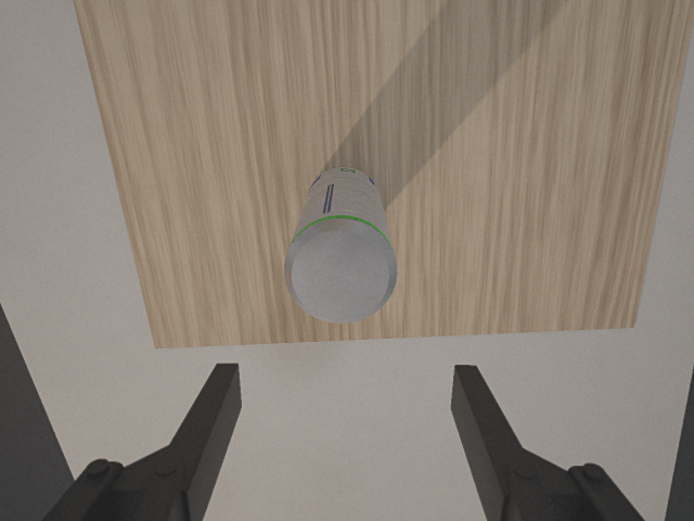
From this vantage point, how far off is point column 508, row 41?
About 30.3 cm
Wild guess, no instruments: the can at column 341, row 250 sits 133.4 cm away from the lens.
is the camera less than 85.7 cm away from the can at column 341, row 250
Yep
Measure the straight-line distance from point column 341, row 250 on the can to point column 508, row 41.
About 19.4 cm
